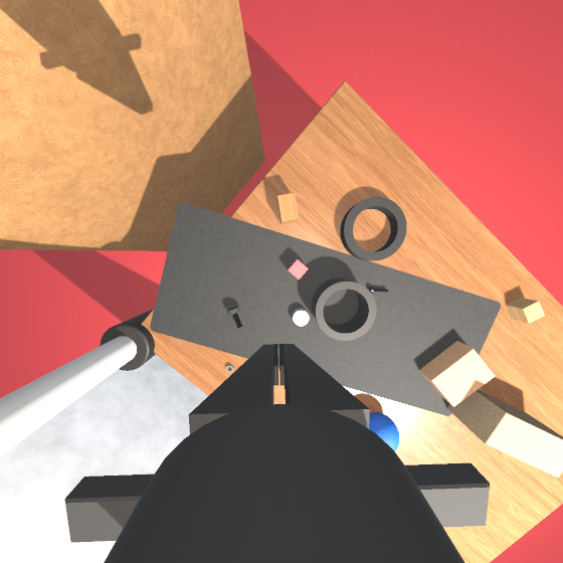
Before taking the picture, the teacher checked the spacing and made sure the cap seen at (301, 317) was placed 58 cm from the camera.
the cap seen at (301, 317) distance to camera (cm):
58
